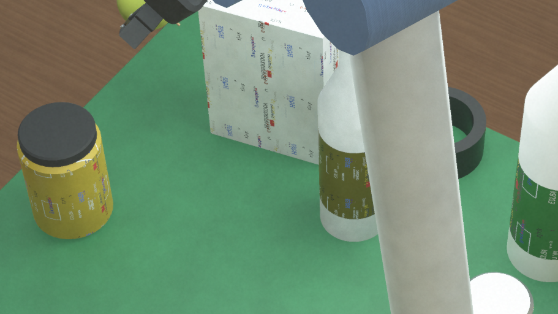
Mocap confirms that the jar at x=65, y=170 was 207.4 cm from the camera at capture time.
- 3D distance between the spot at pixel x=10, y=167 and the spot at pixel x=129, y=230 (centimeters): 139.5
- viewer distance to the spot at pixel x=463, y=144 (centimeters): 219.9
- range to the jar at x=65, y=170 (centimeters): 207.4
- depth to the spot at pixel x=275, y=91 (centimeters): 217.9
